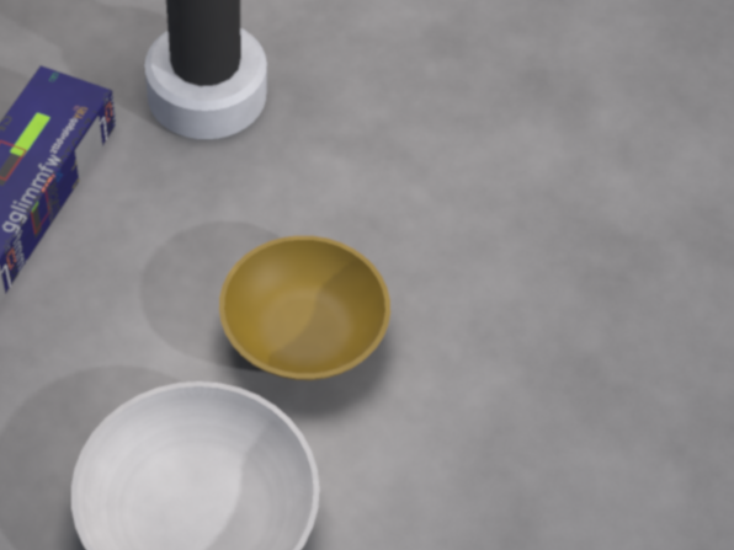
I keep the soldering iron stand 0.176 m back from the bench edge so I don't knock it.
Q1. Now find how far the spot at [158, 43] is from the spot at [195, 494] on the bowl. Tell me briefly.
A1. Around 0.294 m.

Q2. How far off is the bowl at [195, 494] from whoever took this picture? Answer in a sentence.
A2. Its depth is about 0.866 m.

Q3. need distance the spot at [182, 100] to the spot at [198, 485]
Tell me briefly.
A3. Somewhere around 0.243 m.

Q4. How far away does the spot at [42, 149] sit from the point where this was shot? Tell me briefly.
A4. Close to 0.952 m.

